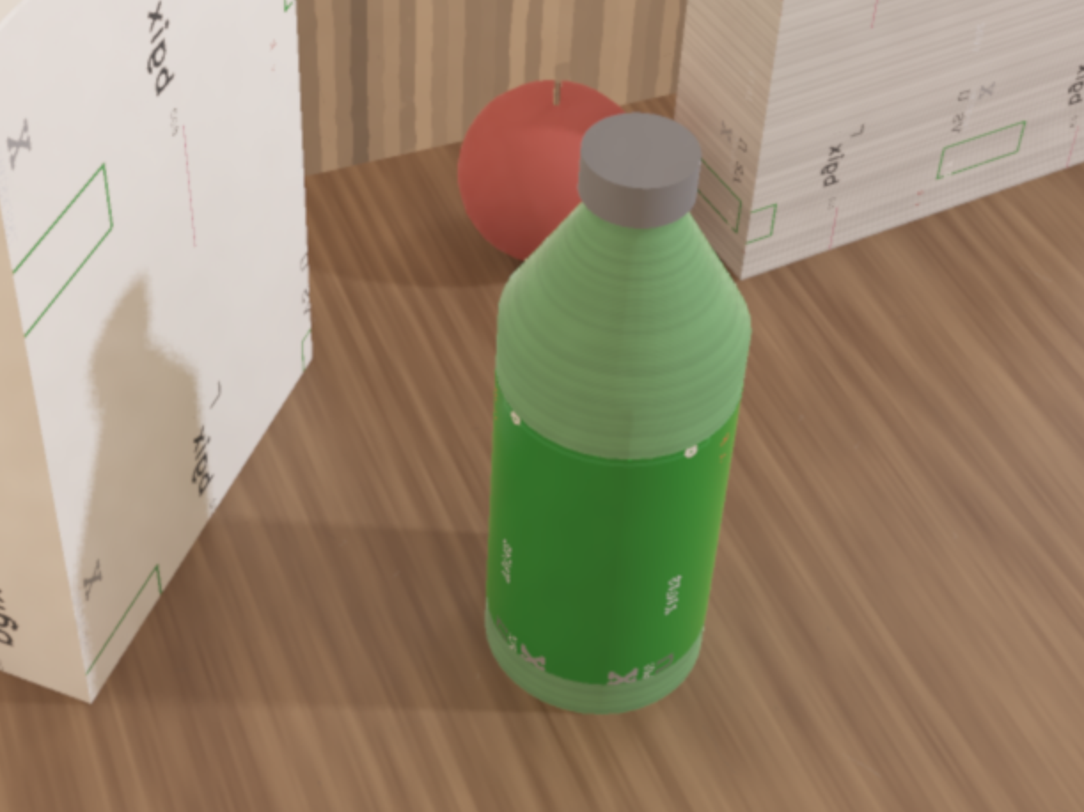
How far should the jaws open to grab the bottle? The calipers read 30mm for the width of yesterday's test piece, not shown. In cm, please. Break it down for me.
Distance ≈ 53.3 cm
Opposite edges: (493, 408), (736, 419)
Span in the image = √((736 - 493)² + (419 - 408)²) = 243 px
Focal length ≈ 1980 px
True span = distance · span in the image / focal length = 53.3 · 243 / 1980 = 6.5 cm
